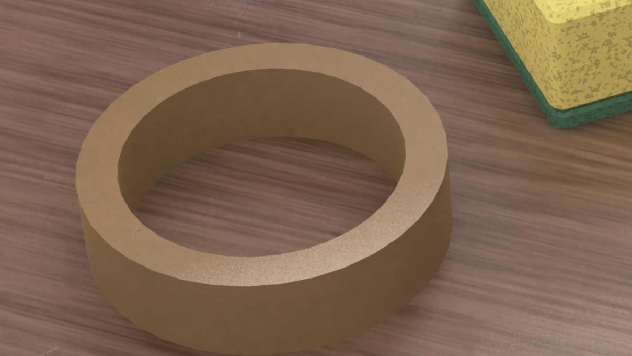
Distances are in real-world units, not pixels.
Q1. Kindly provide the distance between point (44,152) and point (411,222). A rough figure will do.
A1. 12 cm

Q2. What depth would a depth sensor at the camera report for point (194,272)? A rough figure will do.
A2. 88 cm

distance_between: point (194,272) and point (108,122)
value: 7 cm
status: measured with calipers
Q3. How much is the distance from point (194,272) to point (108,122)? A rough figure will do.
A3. 7 cm

